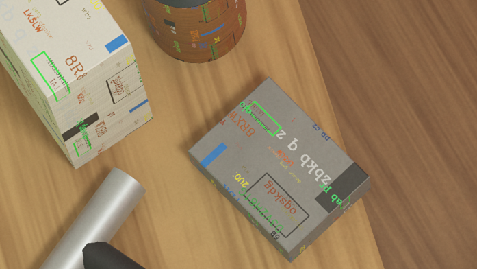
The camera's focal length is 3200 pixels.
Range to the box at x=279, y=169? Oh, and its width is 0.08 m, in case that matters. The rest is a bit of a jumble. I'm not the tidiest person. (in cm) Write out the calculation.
Actual span = 8.0 cm, as given
Endpoints: (226, 115), (332, 223)
Span in pixels = √((332 - 226)² + (223 - 115)²) = 151 px
Depth = focal length × actual span / span in pixels = 3200 × 8.0 / 151 = 169.5 cm
